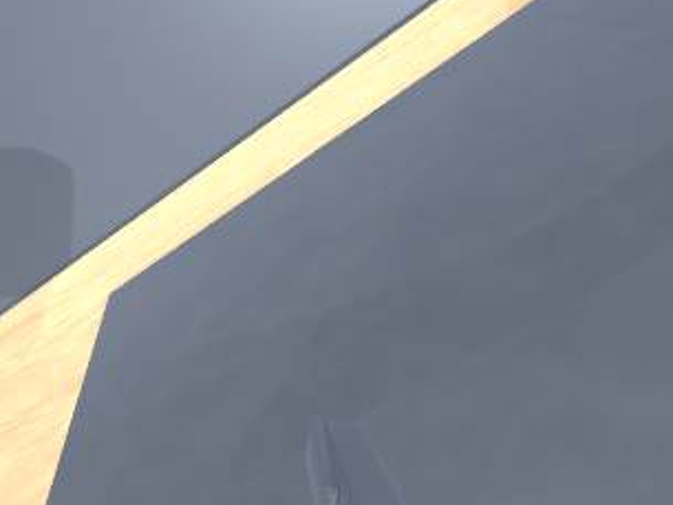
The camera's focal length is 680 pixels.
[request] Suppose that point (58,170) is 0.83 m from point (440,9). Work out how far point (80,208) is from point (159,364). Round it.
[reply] 0.53 m
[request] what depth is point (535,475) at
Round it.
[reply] 0.33 m
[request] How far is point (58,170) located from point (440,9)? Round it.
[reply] 0.83 m
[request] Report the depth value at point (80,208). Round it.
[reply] 0.16 m
